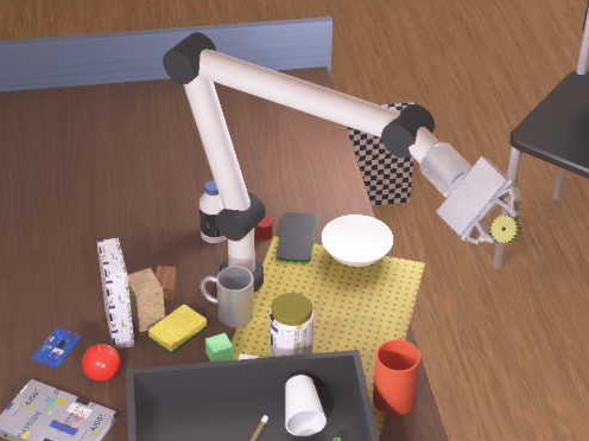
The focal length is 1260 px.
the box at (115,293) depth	2.2 m
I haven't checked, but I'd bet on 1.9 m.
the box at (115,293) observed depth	2.2 m
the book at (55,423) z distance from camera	2.13 m
